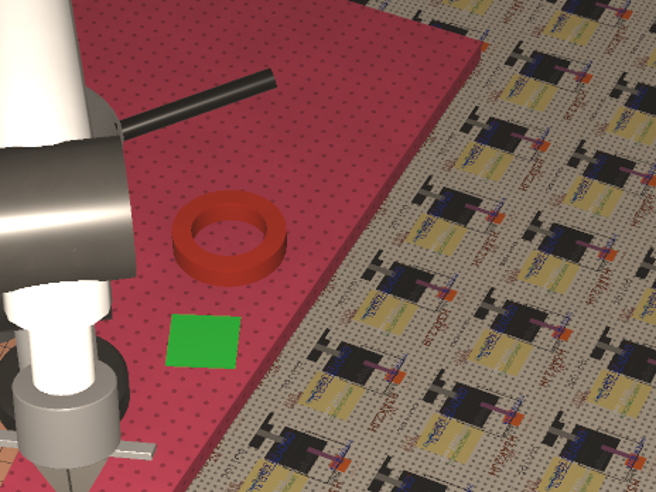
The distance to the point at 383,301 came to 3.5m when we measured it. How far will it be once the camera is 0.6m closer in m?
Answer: 2.9m
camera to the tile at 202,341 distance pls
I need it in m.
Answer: roughly 2.29m
